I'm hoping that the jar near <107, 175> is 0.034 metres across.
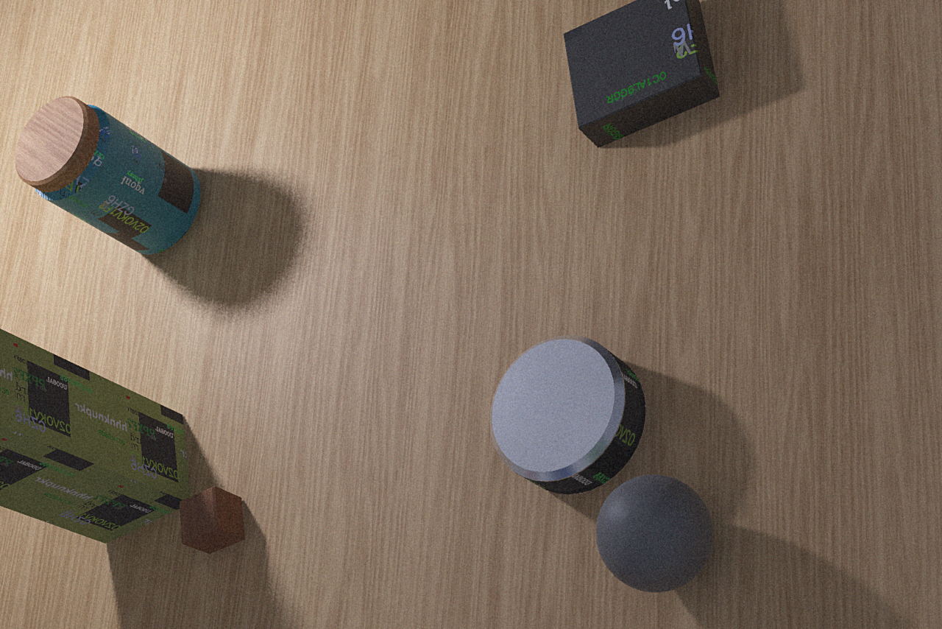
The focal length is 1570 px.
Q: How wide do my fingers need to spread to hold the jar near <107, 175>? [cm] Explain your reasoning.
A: Distance from the camera ~ 107.9 cm
Opposite edges: (81, 220), (134, 131)
Size in the image = sqrt((134 - 81)**2 + (220 - 131)**2) = 104 px
Real size = distance from the camera * size in the image / focal length = 107.9 * 104 / 1570 = 7.1 cm
